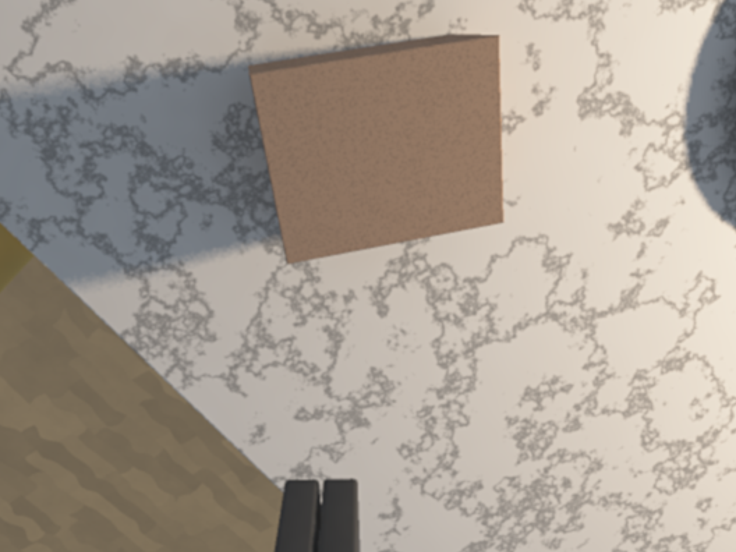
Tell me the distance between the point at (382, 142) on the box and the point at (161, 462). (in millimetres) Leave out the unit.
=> 1163
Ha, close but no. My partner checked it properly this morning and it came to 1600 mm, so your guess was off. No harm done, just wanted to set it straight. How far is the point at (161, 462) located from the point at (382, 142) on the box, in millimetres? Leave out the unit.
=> 1600
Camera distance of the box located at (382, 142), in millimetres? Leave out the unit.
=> 438
